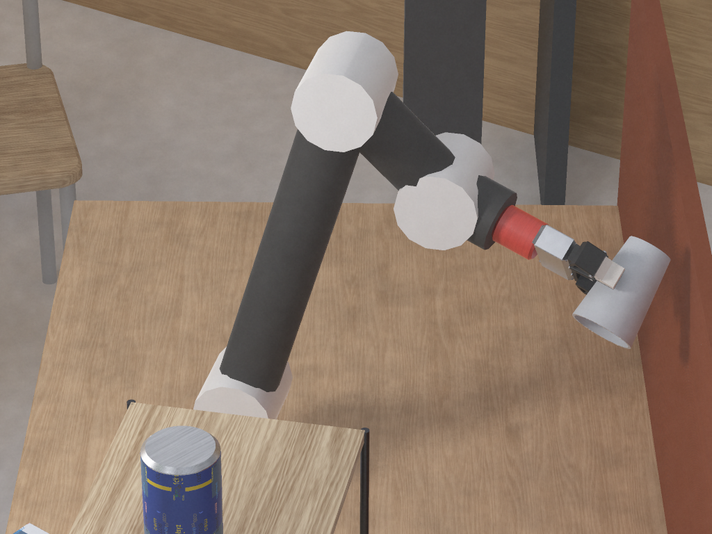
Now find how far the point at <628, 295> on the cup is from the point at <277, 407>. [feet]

1.5 ft.

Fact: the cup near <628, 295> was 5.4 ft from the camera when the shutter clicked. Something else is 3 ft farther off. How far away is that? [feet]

8.4 ft.

